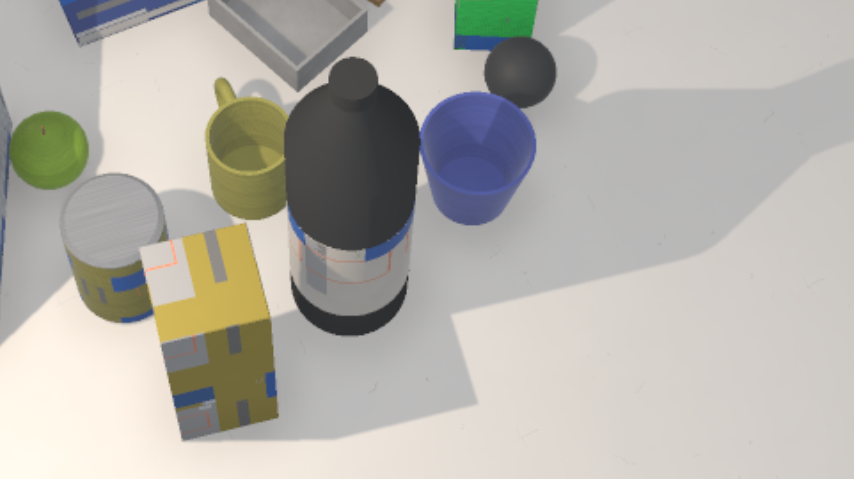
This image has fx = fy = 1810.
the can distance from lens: 1.26 m.
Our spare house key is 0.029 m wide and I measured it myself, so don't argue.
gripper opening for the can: 0.07 m.
